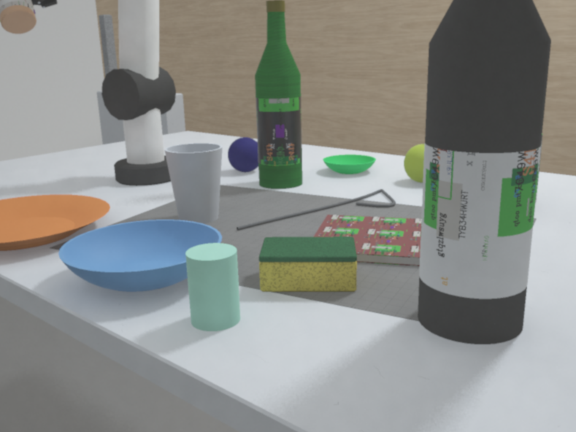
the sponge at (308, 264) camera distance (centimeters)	57
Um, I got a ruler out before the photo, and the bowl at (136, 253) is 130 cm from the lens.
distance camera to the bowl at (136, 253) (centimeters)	130
